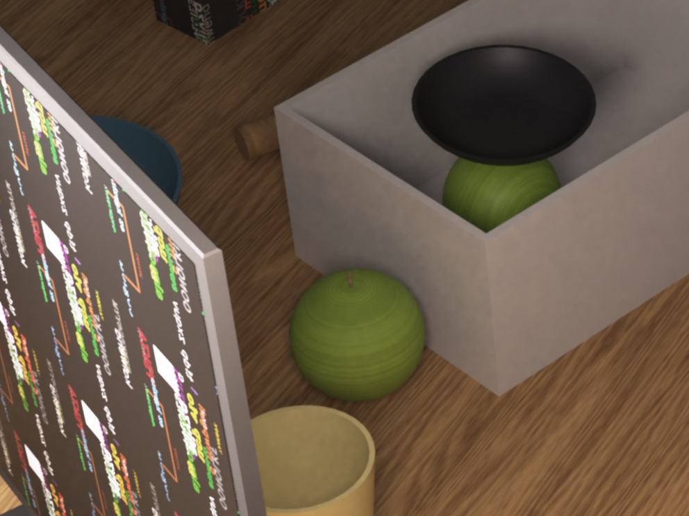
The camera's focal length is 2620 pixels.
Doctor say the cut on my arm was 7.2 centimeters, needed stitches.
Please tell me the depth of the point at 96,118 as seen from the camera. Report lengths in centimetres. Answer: 176.9
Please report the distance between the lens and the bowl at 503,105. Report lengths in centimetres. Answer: 168
